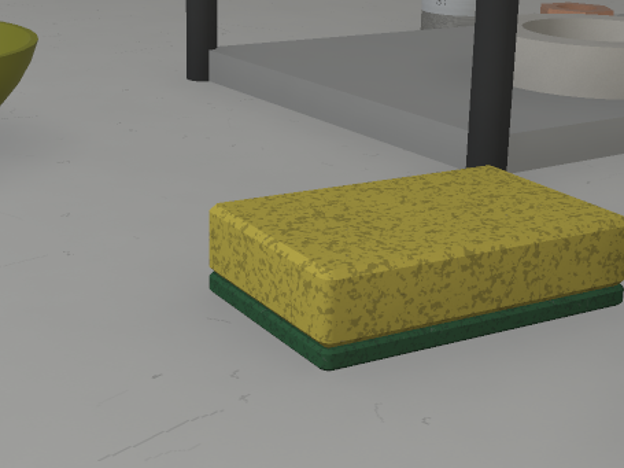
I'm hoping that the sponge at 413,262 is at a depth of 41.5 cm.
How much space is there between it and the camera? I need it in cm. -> Estimated at 31.9 cm.
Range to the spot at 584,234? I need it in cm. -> Depth: 34.8 cm.
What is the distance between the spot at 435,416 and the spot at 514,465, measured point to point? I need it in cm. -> ~2.8 cm
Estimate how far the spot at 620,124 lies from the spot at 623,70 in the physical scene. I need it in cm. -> They're about 4.2 cm apart.
